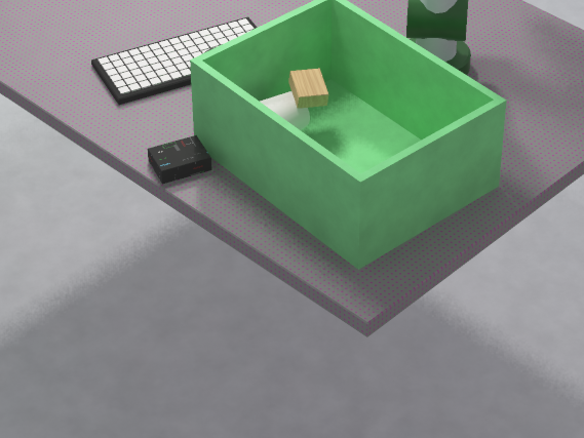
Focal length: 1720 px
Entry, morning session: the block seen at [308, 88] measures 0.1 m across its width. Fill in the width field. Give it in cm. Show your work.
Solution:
Physical size ≈ 10.0 cm, as given
Answer: 10.0 cm
